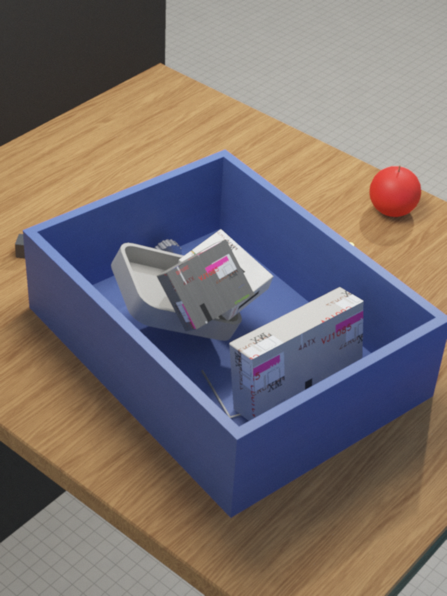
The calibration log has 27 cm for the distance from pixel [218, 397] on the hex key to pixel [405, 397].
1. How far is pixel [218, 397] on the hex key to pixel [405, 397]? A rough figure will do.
27 cm
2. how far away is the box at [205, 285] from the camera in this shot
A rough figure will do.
162 cm
